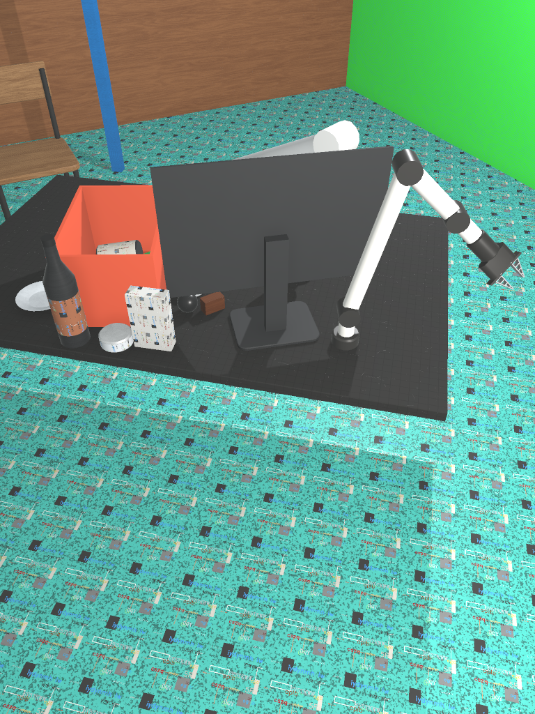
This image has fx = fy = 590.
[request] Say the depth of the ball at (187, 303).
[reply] around 1.59 m
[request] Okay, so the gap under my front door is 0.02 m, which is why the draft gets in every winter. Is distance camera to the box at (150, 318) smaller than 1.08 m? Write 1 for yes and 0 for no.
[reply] 0
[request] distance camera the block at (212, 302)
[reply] around 1.6 m
